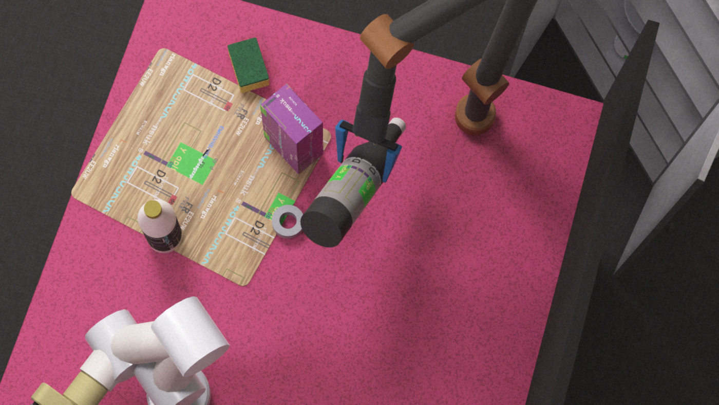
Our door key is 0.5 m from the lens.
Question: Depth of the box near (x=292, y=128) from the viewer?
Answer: Depth: 2.4 m.

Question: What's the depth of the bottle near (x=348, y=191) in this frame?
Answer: Approximately 2.2 m.

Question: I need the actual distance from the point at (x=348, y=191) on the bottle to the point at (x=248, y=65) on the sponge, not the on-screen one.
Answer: Approximately 0.4 m.

